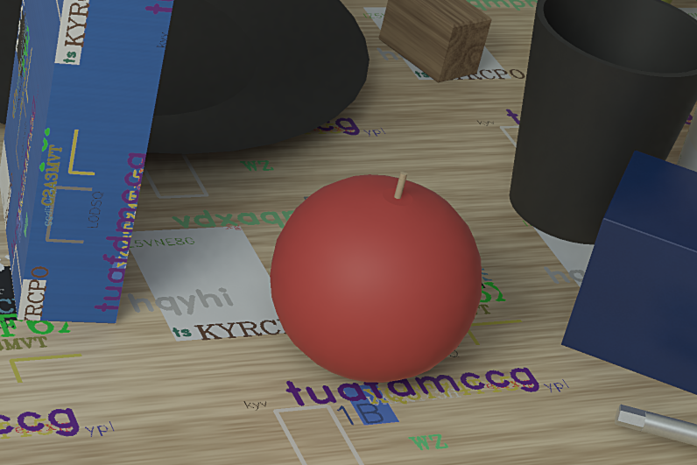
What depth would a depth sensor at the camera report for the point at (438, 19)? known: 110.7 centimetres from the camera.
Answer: 110.7 centimetres
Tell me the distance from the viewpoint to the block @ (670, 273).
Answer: About 89.1 centimetres
